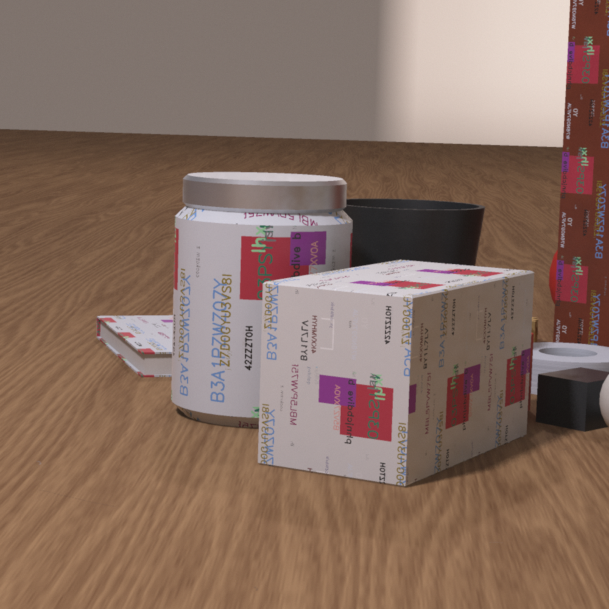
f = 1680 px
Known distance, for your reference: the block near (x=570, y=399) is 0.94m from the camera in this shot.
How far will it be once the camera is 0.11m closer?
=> 0.83m.
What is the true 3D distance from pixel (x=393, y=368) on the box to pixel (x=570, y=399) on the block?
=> 0.19m.
